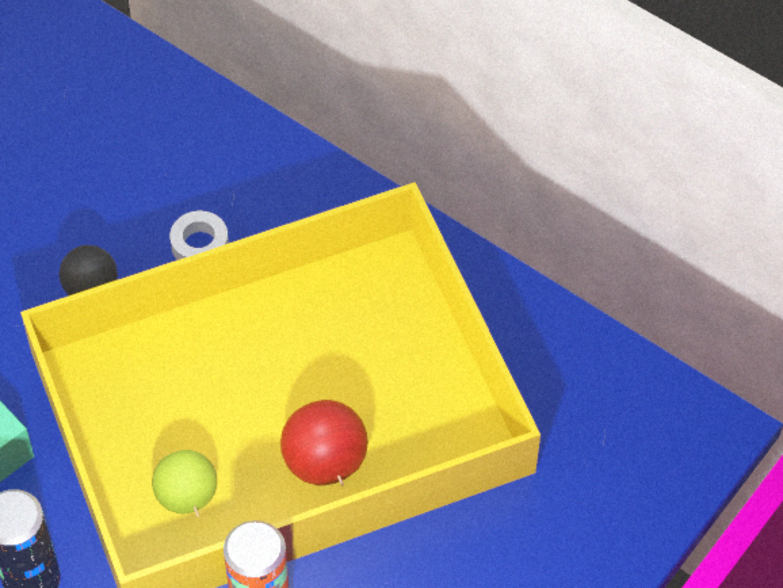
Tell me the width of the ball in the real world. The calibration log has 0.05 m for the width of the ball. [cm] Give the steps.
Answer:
Actual size ≈ 5.0 cm (from the question)
So the width is 5.0 cm.
